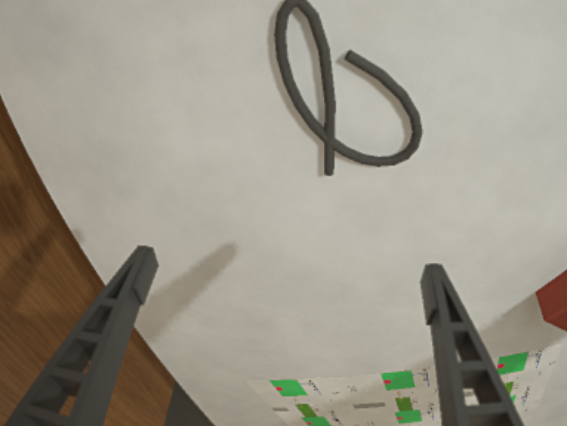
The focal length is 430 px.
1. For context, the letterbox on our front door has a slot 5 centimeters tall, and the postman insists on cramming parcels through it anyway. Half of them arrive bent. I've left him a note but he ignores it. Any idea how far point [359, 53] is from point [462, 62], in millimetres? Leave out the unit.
45
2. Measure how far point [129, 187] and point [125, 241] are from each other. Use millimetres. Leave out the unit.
52
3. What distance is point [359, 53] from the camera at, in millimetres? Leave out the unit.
171
